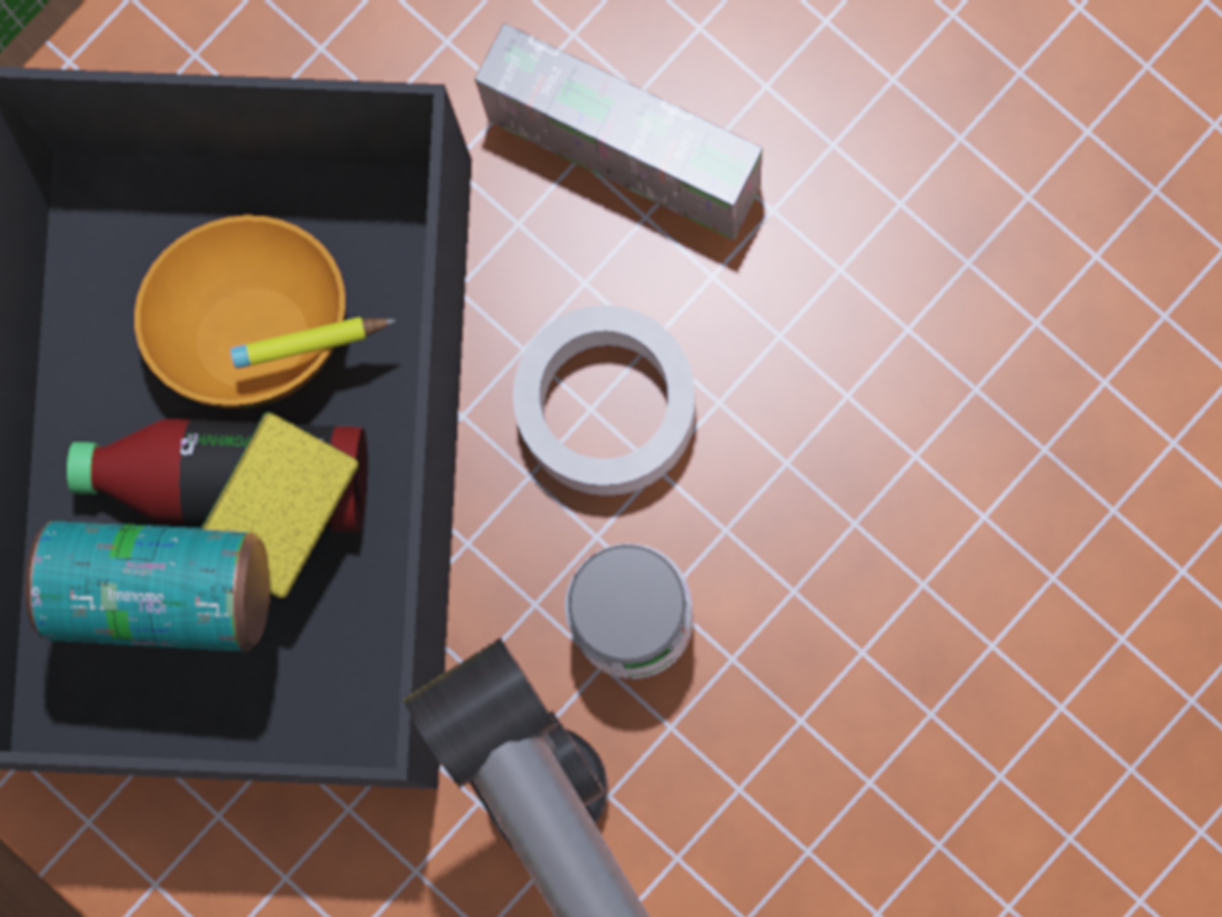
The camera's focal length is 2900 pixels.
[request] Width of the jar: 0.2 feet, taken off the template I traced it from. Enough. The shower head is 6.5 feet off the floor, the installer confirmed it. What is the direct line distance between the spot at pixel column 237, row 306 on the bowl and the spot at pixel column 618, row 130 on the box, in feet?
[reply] 0.7 feet
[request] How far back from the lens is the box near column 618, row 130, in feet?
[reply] 4.7 feet
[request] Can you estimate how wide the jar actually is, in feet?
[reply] 0.2 feet
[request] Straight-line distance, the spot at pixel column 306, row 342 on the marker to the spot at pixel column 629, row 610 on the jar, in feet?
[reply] 0.7 feet
